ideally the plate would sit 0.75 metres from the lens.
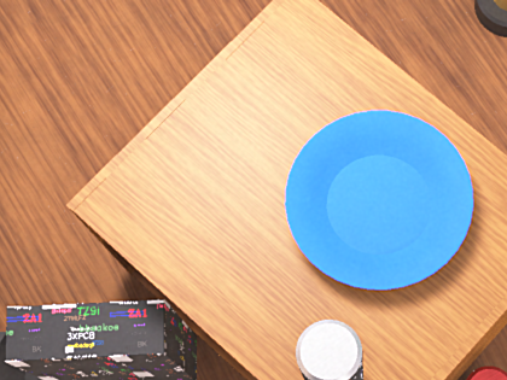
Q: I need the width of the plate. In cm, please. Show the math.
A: Distance from the camera ≈ 96.6 cm
Opposite edges: (285, 200), (472, 200)
Span in pixels = 472 - 285 = 187 px
Focal length ≈ 1040 px
Physical span = distance from the camera · span in pixels / focal length = 96.6 · 187 / 1040 = 17.4 cm
